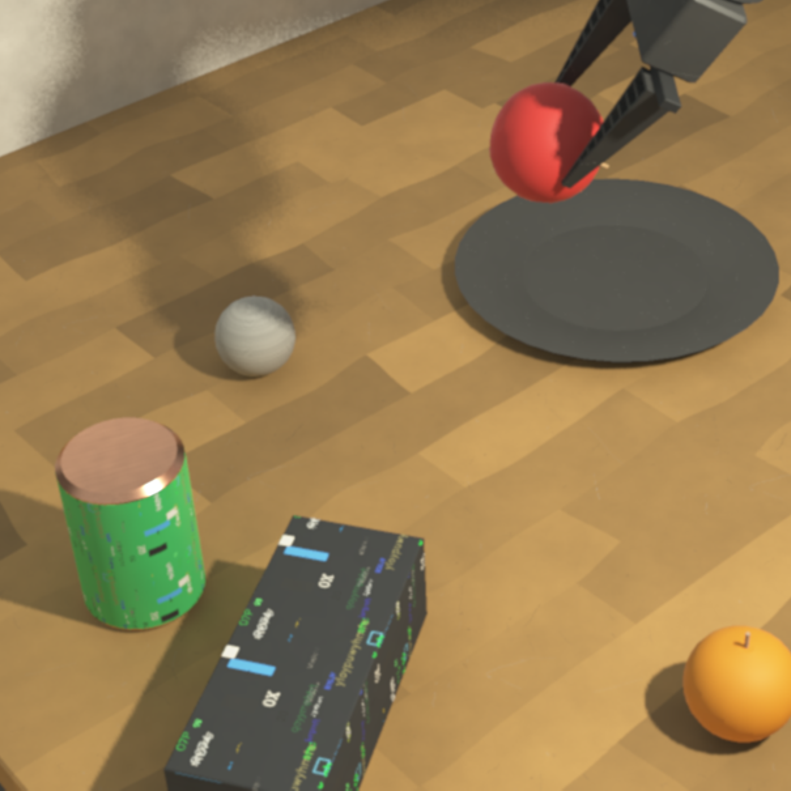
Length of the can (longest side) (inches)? about 5 in
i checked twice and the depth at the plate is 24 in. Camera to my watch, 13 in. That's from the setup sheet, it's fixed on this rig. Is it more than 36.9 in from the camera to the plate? no
